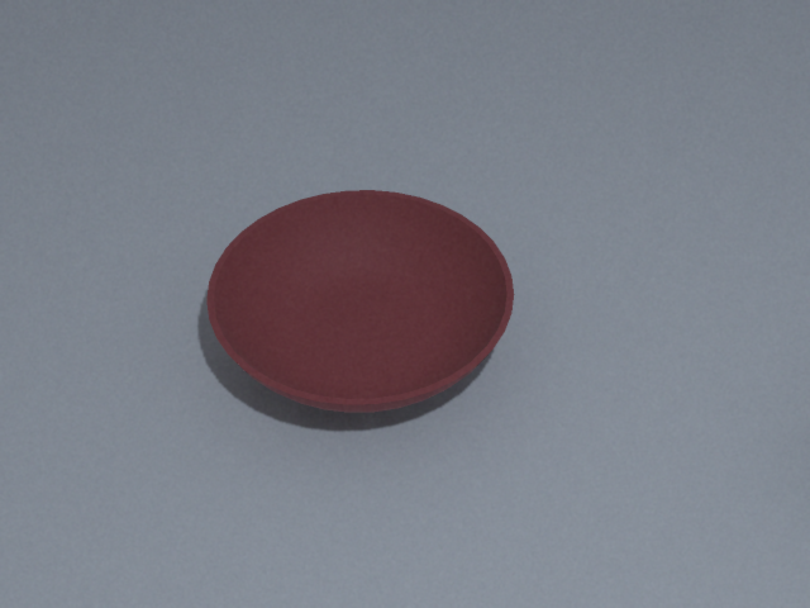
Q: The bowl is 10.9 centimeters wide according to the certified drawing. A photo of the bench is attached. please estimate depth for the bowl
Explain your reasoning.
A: True size ~ 10.9 cm (your figure)
Edge pixels: (206, 301), (513, 301)
Apparent size = 513 - 206 = 307 px
Focal length ~ 1260 px
Distance from the camera = focal length * true size / apparent size = 1260 * 10.9 / 307 = 44.7 cm
